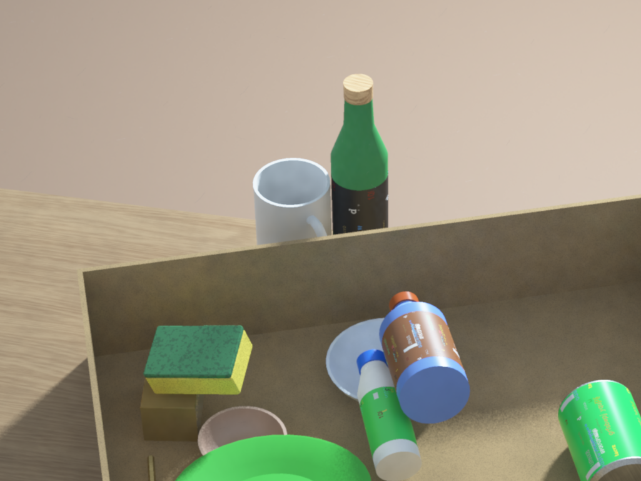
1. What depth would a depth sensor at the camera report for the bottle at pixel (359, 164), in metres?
I'd say 2.05 meters.
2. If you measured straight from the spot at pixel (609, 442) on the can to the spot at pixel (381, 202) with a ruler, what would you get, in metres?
Around 0.39 meters.
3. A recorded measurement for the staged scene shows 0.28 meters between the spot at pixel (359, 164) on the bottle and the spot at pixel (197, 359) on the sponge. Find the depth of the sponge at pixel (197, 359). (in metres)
1.88 meters.
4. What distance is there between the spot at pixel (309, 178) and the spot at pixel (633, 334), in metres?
It comes to 0.37 meters.
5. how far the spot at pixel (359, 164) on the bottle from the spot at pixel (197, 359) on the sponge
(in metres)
It comes to 0.28 meters.
